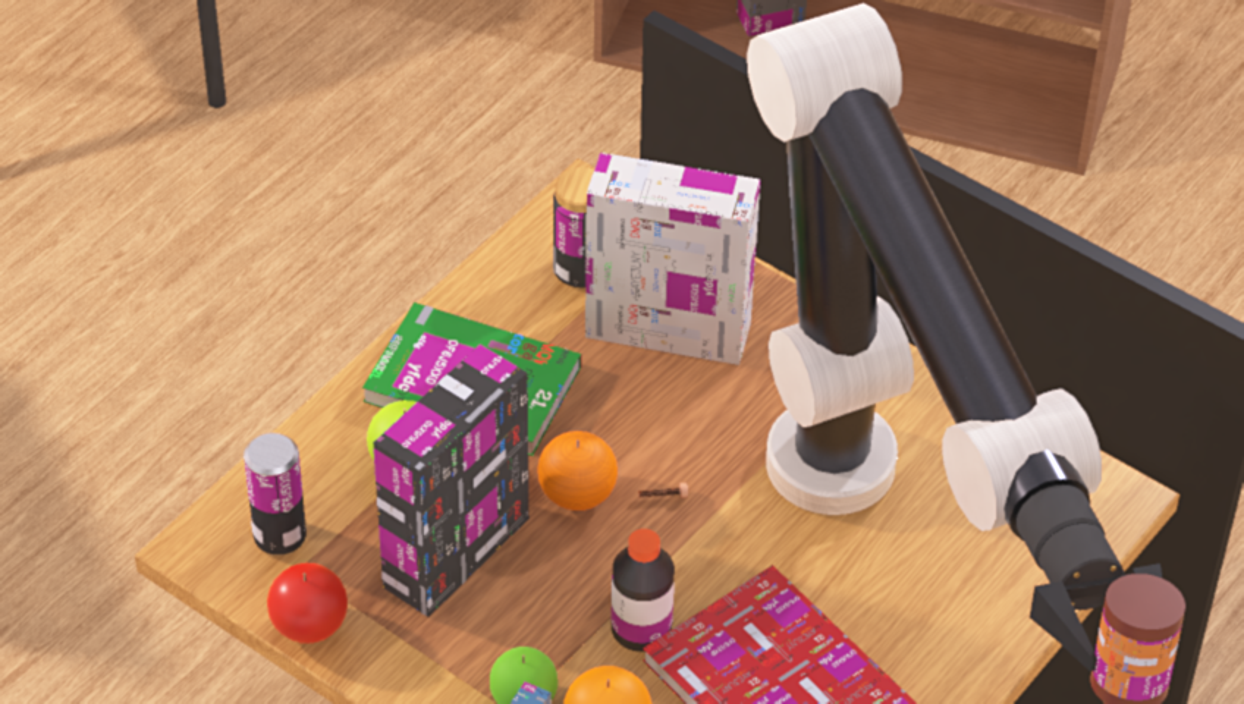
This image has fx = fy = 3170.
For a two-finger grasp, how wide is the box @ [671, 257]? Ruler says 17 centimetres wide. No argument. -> The span of the box @ [671, 257] from edge to edge is 17 centimetres.
